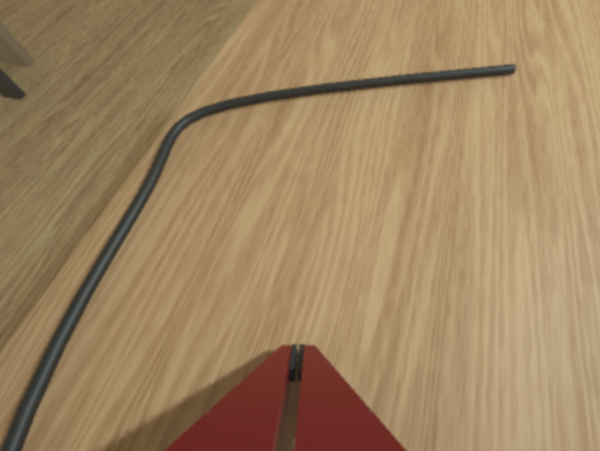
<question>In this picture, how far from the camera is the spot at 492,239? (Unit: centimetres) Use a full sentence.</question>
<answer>Measured from the camera, the spot at 492,239 is 15.6 centimetres away.</answer>
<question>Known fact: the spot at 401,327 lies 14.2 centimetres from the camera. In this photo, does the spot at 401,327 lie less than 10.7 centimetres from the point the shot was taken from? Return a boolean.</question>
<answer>false</answer>
